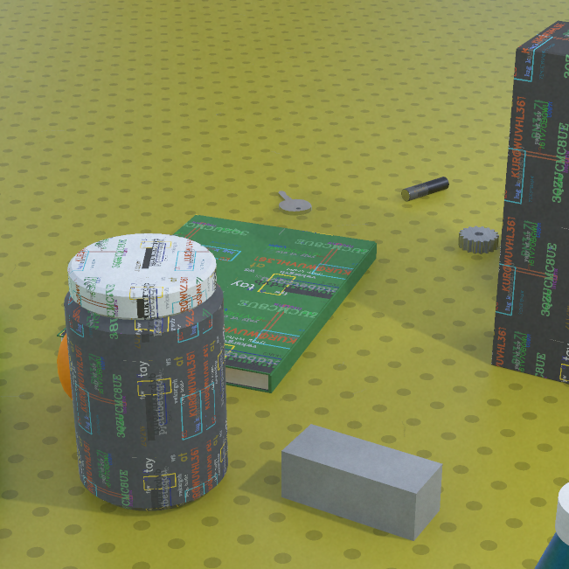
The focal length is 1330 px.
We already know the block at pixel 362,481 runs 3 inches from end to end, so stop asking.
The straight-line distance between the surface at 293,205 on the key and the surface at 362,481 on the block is 15 inches.
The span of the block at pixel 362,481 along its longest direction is 3 inches.
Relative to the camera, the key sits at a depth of 37 inches.
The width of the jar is 3 inches.
